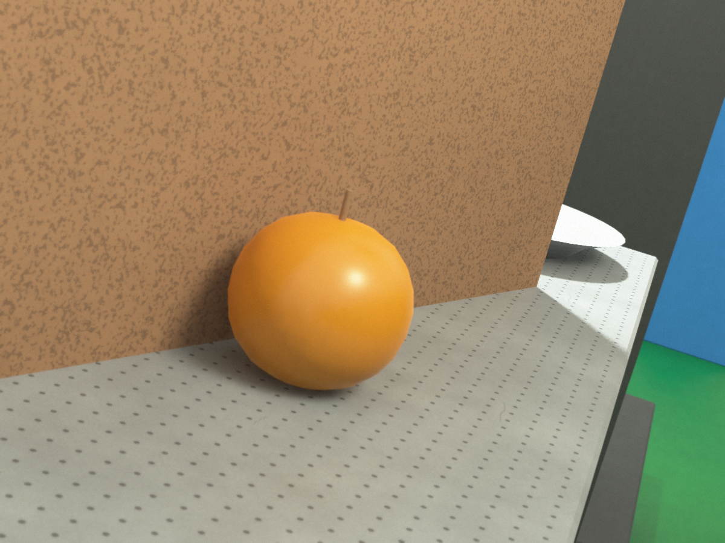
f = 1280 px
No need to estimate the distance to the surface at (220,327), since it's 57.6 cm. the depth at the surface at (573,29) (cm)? 75.6 cm
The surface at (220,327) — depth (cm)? 57.6 cm
